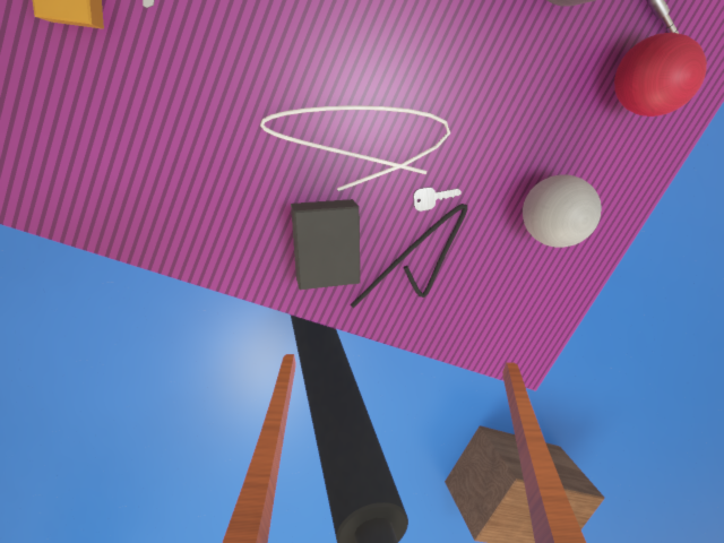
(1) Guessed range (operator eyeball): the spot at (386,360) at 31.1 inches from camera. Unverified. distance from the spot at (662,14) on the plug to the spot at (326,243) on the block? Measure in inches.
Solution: 14.1
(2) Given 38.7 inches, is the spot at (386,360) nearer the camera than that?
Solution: No
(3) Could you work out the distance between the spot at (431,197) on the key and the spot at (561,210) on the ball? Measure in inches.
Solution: 4.4
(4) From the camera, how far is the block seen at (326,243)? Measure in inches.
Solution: 15.1
